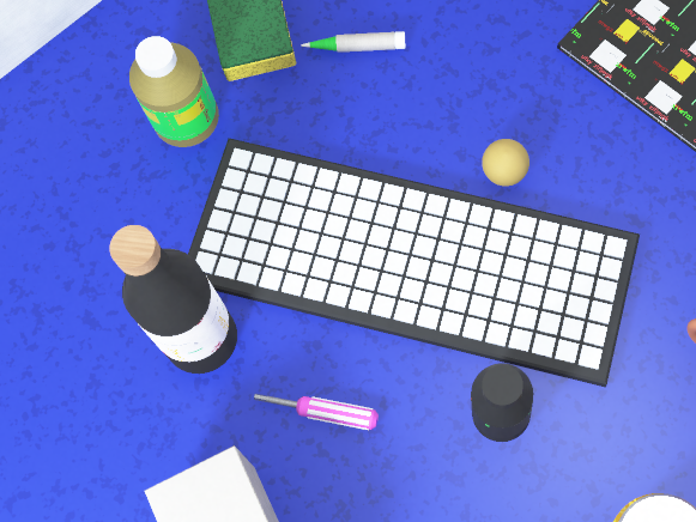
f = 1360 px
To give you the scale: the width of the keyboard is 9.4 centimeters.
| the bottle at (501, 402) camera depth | 71.5 centimeters |
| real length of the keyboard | 25.7 centimeters |
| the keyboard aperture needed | 9.4 centimeters |
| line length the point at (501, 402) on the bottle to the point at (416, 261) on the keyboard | 12.2 centimeters |
